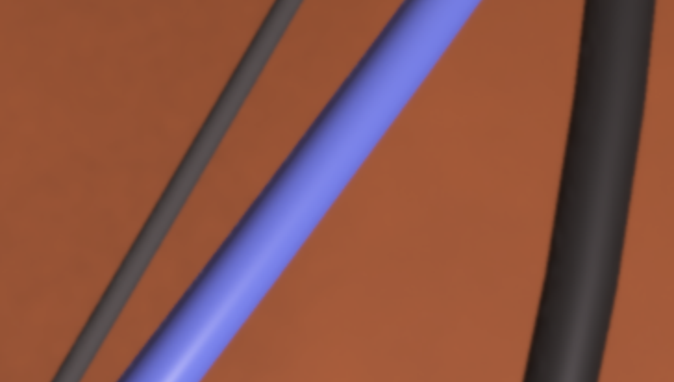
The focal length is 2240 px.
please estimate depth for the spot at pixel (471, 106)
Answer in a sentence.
The spot at pixel (471, 106) is at a depth of 548 millimeters.
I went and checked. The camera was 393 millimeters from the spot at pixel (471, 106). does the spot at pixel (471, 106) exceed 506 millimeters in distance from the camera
Nope
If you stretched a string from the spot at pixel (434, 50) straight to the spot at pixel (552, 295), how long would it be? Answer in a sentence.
Measured point to point, the spot at pixel (434, 50) and the spot at pixel (552, 295) are 82 millimeters apart.
